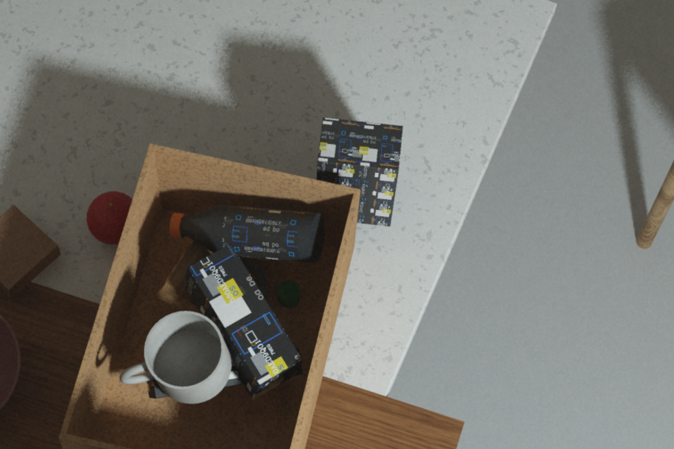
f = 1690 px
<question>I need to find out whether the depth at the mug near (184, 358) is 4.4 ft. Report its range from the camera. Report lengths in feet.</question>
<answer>6.5</answer>
